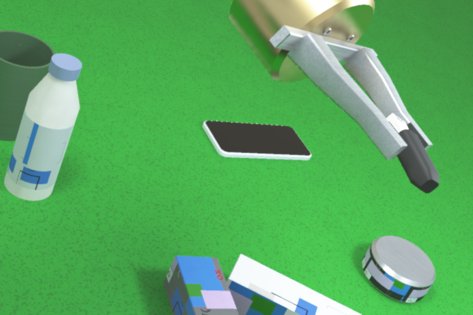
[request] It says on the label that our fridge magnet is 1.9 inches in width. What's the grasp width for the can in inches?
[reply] Approx. 3.2 inches
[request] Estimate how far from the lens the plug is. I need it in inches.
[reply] Approx. 16.2 inches
